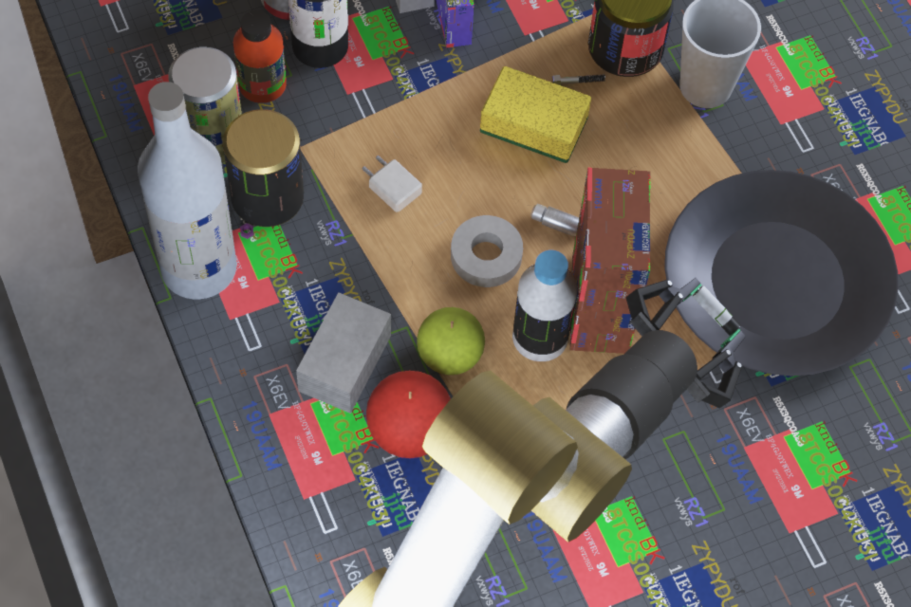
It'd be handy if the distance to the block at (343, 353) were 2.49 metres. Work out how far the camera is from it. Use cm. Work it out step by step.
Actual span: about 6.4 cm
Opposite edges: (314, 336), (373, 367)
Span in the image = sqrt((373 - 314)^2 + (367 - 336)^2) = 67 px
Focal length: about 1870 px
Depth = focal length * actual span / span in the image = 1870 * 6.4 / 67 = 178.6 cm
